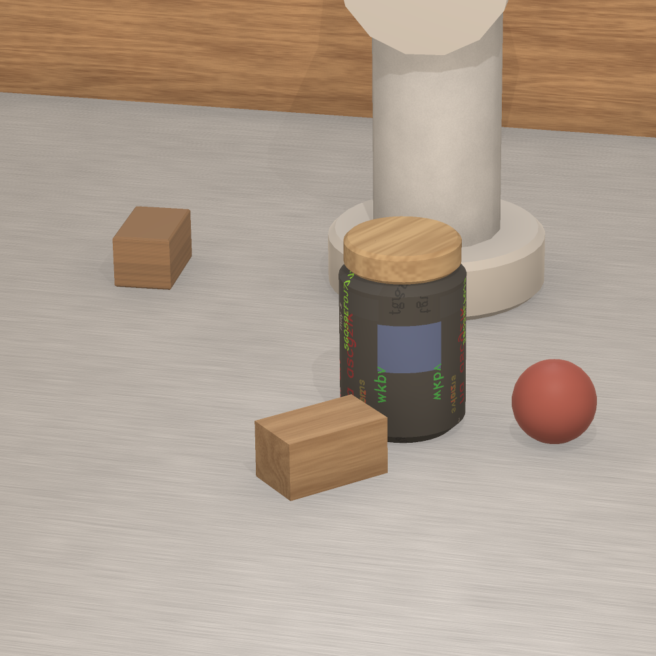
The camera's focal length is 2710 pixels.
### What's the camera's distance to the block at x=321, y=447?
1.31 metres

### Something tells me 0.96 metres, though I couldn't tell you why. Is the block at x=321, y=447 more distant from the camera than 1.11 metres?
yes

